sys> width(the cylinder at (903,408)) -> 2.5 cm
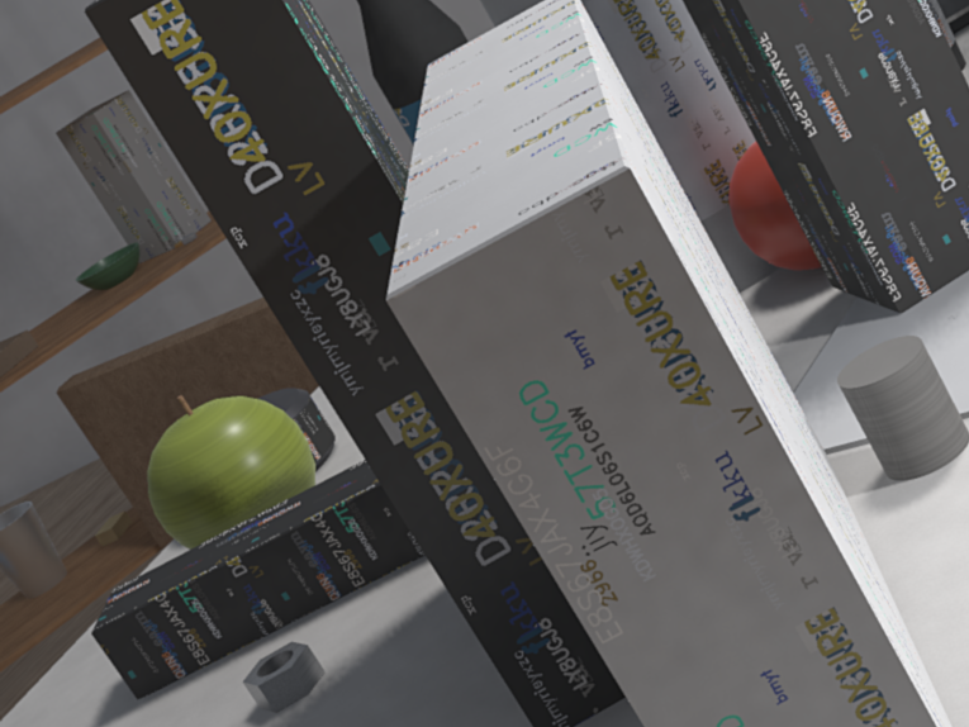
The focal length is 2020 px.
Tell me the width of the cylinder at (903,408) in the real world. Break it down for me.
Real size ≈ 2.5 cm (as stated)
No estimate is needed, so the answer is 2.5 cm.
